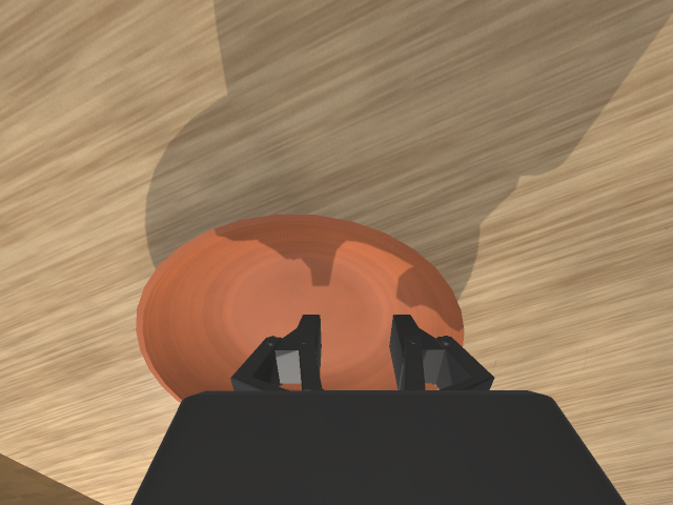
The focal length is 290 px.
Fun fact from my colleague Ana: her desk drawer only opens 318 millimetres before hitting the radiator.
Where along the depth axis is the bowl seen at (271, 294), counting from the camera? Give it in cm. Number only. 17
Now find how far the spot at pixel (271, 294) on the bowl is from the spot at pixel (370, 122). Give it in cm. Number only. 10.6
